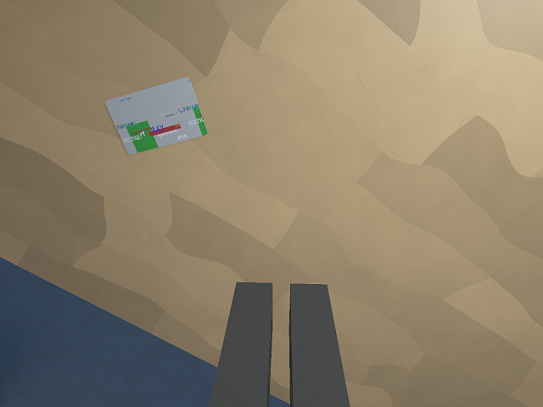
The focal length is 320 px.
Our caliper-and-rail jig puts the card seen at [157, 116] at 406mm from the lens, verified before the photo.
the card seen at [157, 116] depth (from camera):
406mm
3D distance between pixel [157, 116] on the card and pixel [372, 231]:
328mm
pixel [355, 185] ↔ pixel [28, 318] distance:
2210mm
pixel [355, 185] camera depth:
432mm
